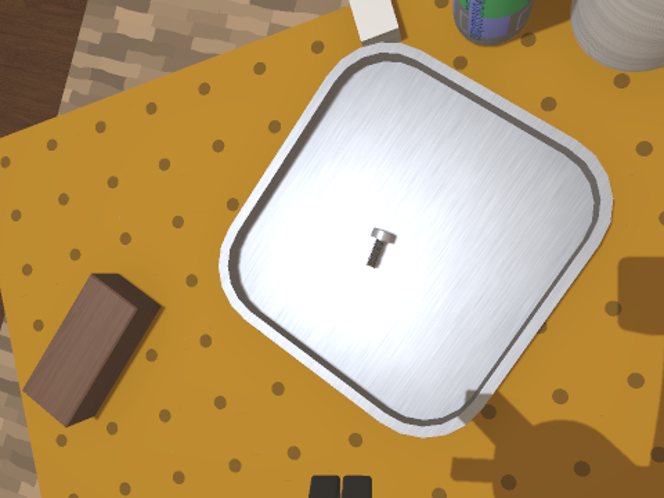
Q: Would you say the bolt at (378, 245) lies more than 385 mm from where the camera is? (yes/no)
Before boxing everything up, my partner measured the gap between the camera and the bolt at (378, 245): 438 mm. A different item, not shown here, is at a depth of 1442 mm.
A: yes
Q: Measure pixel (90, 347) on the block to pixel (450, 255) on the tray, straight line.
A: 344 mm
